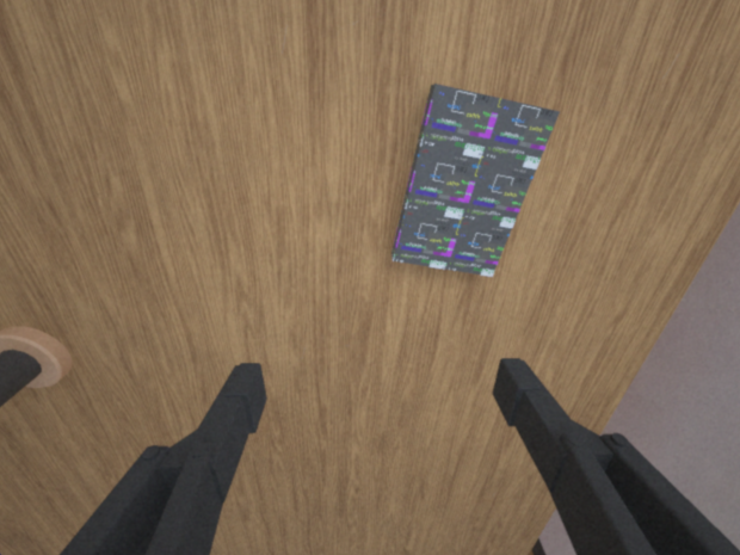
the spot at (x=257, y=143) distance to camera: 30.8 cm
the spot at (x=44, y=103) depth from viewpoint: 28.8 cm
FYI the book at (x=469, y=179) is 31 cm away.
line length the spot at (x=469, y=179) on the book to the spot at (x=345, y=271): 16.9 cm
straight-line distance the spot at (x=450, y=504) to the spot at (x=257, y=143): 71.2 cm
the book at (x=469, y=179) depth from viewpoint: 31 cm
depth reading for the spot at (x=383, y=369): 45.2 cm
